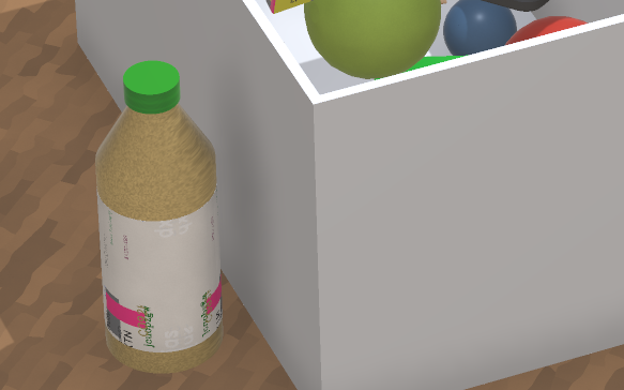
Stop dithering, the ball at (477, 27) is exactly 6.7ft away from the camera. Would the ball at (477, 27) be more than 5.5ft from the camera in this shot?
Yes.
